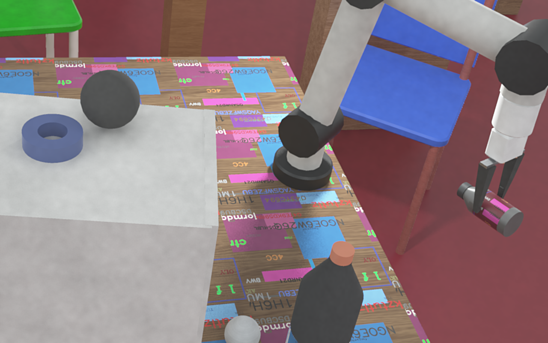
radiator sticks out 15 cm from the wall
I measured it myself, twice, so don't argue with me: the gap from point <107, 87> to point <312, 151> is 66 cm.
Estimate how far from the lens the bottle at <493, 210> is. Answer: 132 cm
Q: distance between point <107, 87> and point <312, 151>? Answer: 66 cm
